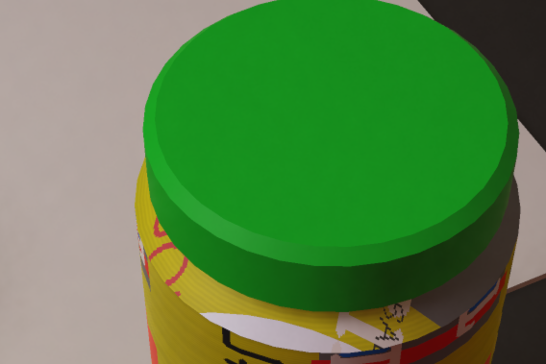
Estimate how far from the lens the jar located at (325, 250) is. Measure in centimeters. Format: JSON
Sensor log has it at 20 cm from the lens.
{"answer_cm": 20}
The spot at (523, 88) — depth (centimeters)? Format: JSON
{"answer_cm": 43.5}
